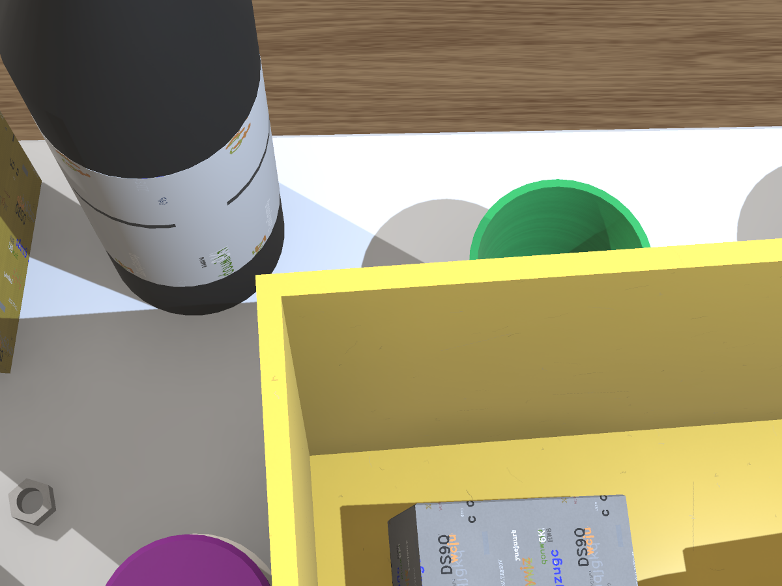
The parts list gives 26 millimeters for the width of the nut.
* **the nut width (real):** 26 millimeters.
